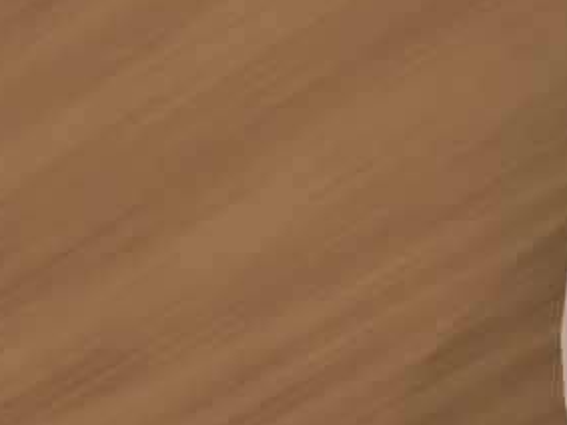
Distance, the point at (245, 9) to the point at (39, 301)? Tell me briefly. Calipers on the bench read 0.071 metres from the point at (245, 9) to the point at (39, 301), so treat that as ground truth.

From what you told me, 0.071 metres.

